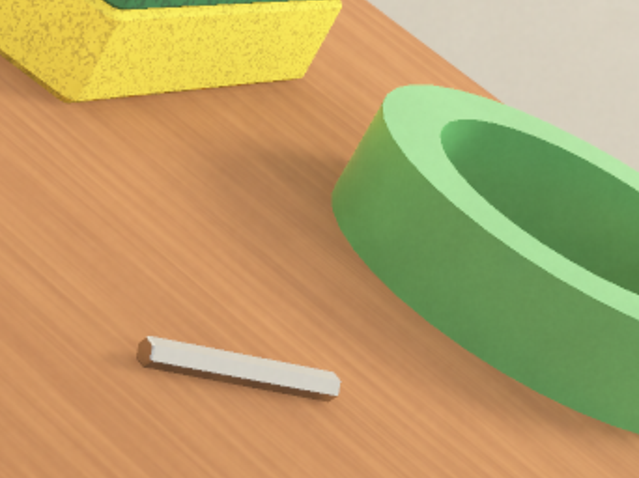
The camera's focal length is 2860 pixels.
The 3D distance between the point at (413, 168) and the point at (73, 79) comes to 2.9 in.
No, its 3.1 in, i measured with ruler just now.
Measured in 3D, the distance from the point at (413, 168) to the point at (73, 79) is 3.1 in.
